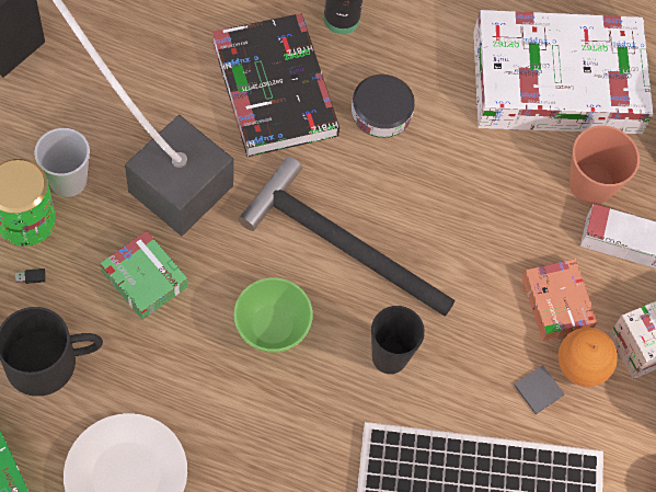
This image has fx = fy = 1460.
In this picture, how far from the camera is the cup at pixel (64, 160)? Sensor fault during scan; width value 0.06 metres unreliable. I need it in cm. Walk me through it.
Actual size ≈ 6.5 cm
Endpoints: (37, 162), (88, 162)
Apparent size = 88 − 37 = 51 px
Depth = focal length × actual size / apparent size = 1460 × 6.5 / 51 = 186.1 cm
